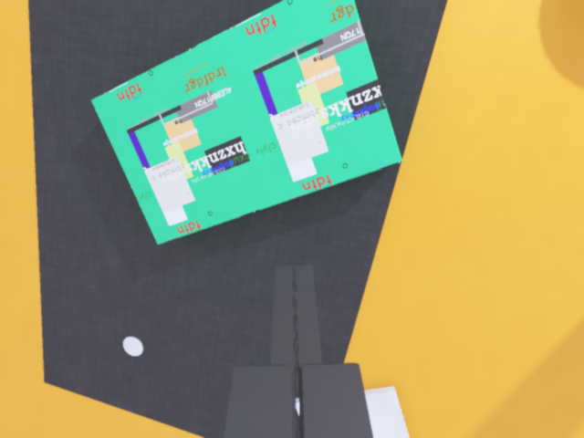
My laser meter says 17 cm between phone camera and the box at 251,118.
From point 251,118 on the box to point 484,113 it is 12 cm.
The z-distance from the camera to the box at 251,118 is 17 cm.
